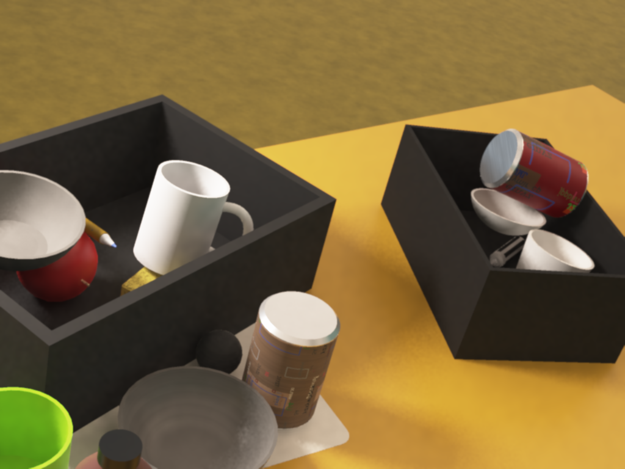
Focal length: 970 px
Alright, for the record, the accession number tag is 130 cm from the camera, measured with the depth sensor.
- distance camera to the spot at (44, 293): 93.4 cm.
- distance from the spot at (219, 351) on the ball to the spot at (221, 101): 202.1 cm.
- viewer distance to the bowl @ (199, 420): 87.8 cm.
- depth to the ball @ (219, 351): 91 cm.
